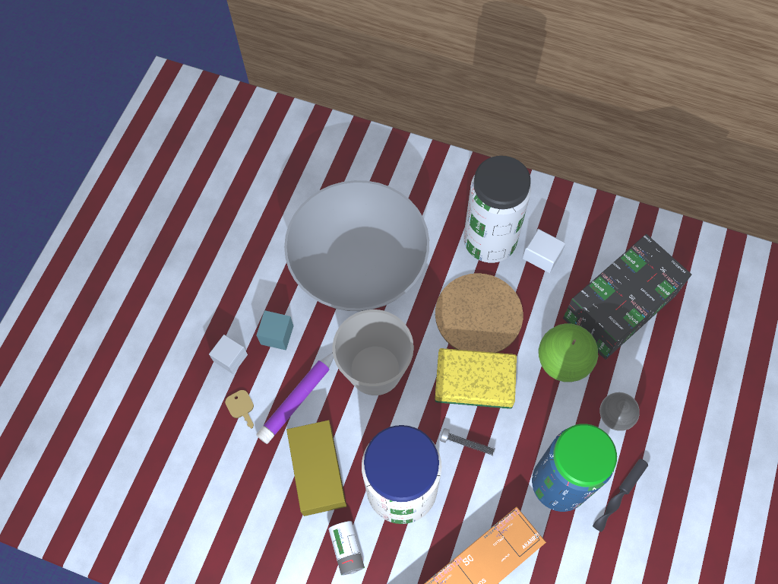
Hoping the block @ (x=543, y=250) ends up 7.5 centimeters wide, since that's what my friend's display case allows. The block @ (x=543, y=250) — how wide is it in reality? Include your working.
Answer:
Depth ≈ 102.0 cm
Edges: (528, 242), (558, 258)
Span in pixels = √((558 − 528)² + (258 − 242)²) = 34 px
Focal length ≈ 850 px
Physical span = depth × span in pixels ÷ focal length = 102.0 × 34 ÷ 850 = 4.1 cm
